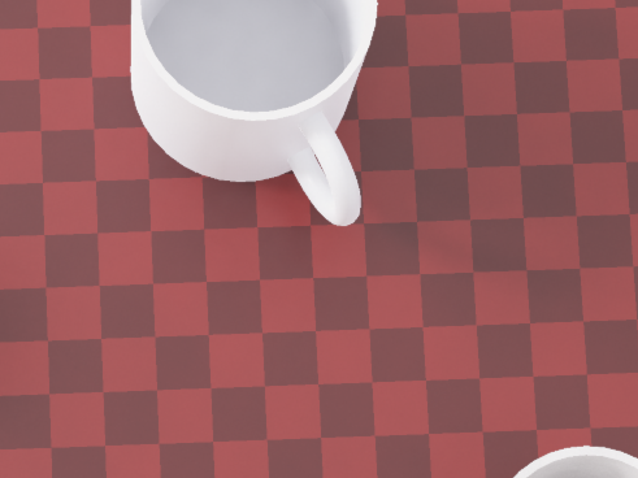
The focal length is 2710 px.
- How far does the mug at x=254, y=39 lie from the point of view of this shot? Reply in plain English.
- Relative to the camera, the mug at x=254, y=39 sits at a depth of 107.8 centimeters.
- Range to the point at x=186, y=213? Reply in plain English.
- The camera sees the point at x=186, y=213 at a depth of 106.8 centimeters.
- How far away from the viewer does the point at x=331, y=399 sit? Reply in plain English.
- The depth at the point at x=331, y=399 is 106 centimeters.
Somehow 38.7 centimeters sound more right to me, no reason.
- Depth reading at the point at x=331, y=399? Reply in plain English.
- The camera sees the point at x=331, y=399 at a depth of 106 centimeters.
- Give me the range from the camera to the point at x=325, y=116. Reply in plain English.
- The point at x=325, y=116 has a depth from the camera of 100.2 centimeters.
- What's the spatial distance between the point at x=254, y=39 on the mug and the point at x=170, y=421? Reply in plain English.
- A straight line from the point at x=254, y=39 on the mug to the point at x=170, y=421 would be 15.5 centimeters long.
